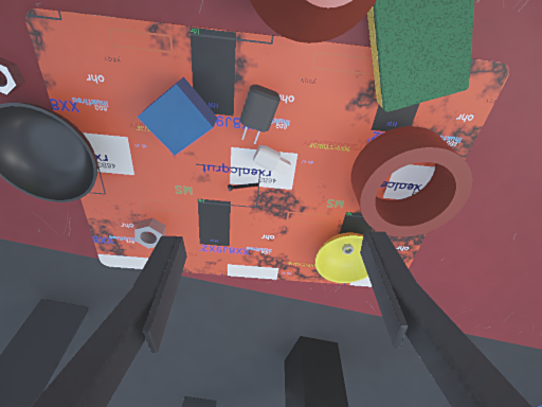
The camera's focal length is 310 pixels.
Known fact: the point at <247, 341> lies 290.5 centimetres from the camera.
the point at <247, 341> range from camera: 290.5 centimetres
